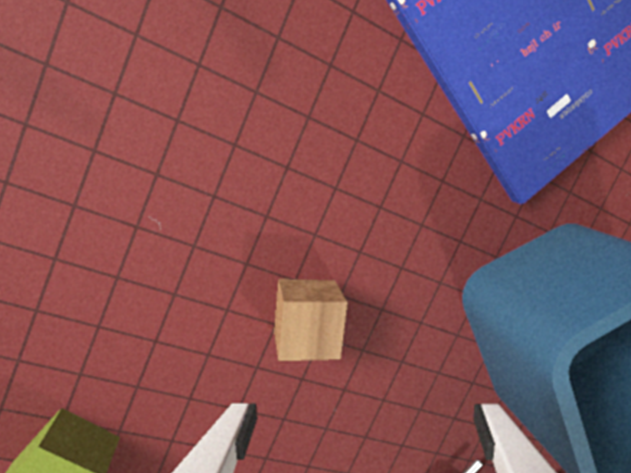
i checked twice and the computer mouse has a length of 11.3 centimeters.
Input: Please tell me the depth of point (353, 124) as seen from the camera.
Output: About 20.3 centimeters
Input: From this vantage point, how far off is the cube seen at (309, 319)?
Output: About 19.4 centimeters
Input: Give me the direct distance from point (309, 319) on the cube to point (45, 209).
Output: About 11.5 centimeters
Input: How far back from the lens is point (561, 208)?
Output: About 23 centimeters
